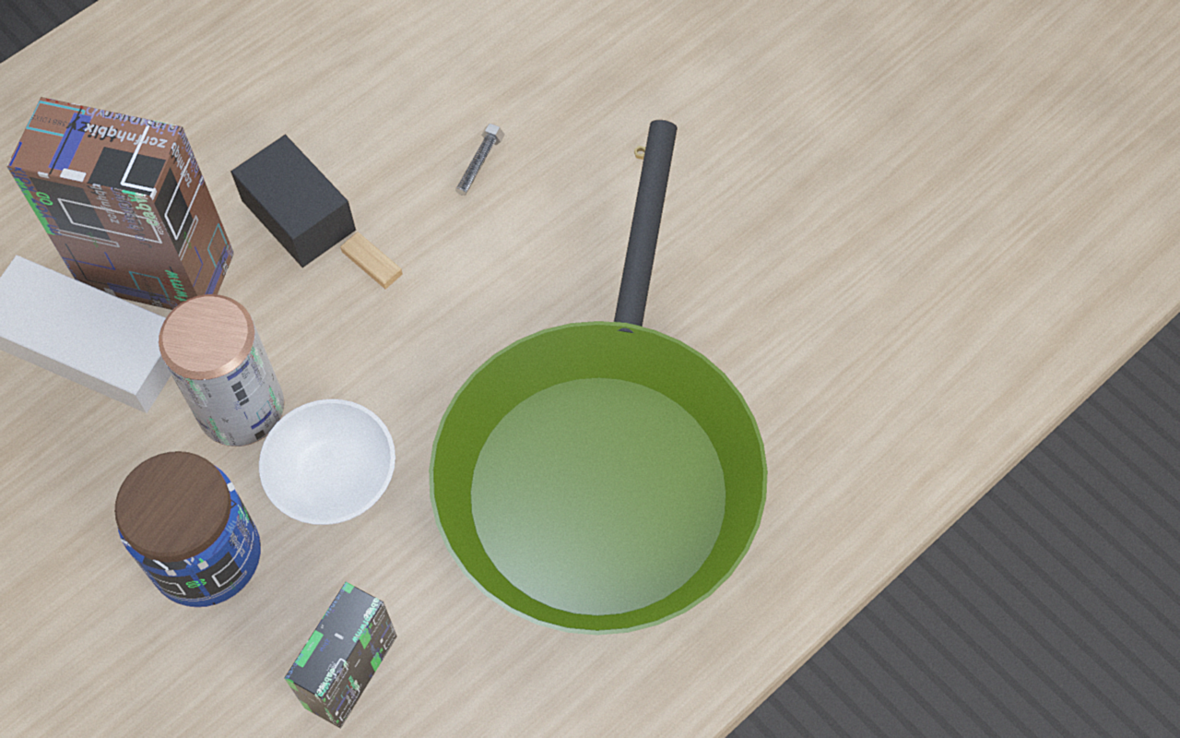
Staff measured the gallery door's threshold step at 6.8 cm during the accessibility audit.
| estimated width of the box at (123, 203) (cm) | 16 |
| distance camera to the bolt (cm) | 128.2 |
